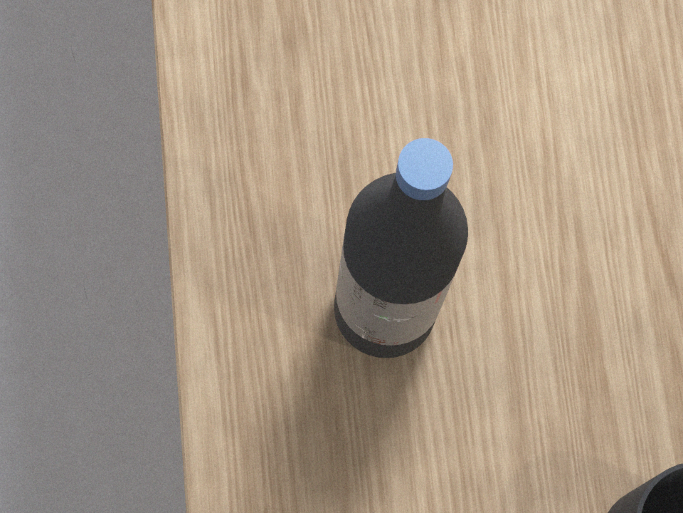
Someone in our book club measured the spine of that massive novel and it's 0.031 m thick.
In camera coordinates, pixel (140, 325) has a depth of 1.988 m.
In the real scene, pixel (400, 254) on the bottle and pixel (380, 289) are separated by 0.045 m, point to point.
